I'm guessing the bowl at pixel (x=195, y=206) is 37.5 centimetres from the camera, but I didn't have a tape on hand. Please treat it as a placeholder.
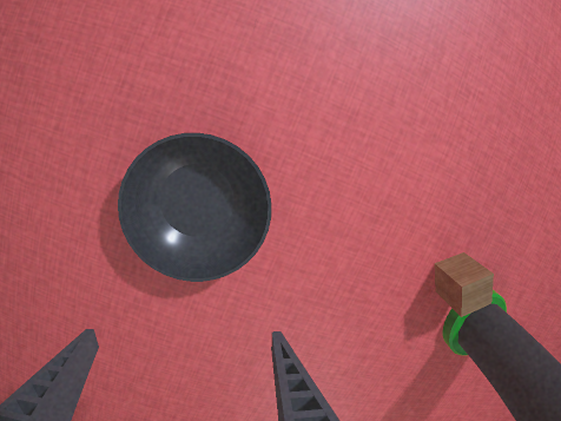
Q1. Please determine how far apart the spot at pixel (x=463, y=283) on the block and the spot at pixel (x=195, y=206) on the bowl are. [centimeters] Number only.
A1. 26.4

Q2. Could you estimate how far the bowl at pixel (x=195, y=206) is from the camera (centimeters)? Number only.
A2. 30.9

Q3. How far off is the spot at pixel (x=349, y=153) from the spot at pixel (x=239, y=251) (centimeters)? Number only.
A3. 13

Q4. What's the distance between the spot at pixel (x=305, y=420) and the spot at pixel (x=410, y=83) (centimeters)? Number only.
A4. 30.3

